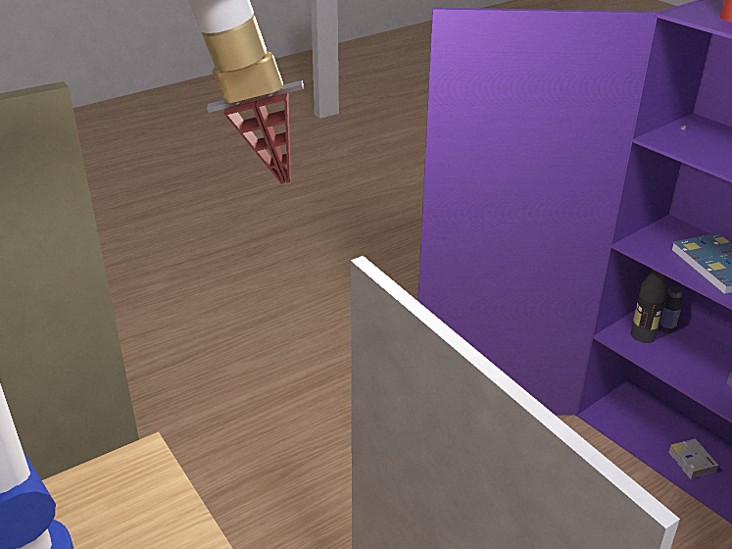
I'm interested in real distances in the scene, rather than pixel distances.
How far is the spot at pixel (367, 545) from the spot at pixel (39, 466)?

55 centimetres

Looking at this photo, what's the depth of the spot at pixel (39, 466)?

119 centimetres

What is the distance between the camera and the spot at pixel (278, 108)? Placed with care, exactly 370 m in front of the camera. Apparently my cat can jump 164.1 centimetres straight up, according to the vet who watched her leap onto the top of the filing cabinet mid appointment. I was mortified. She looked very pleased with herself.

It looks closer to 370.8 centimetres, so I'd double-check that 370 m.

